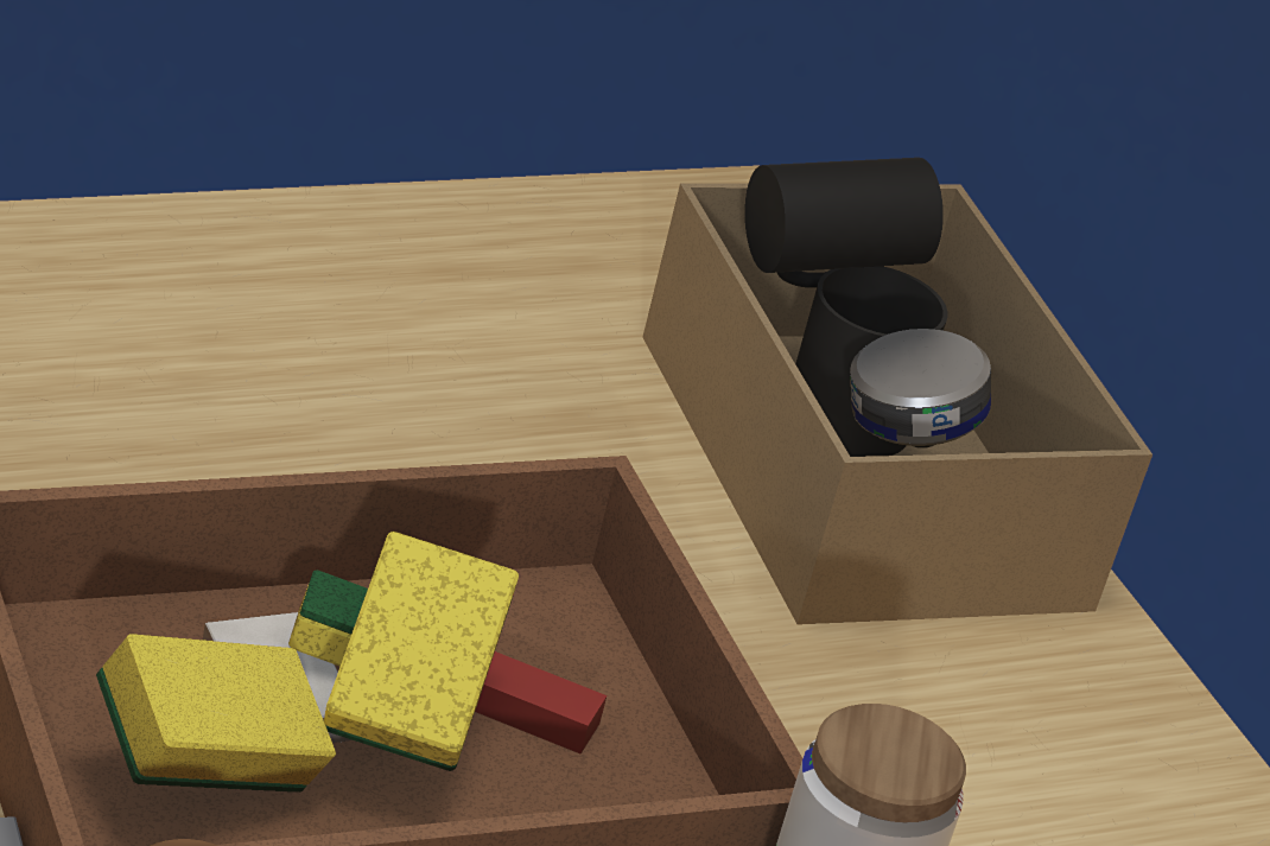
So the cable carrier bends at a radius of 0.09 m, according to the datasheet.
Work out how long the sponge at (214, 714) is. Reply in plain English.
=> The span of the sponge at (214, 714) along its longest direction is 0.11 m.
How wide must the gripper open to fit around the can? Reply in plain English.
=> The span of the can from edge to edge is 0.08 m.
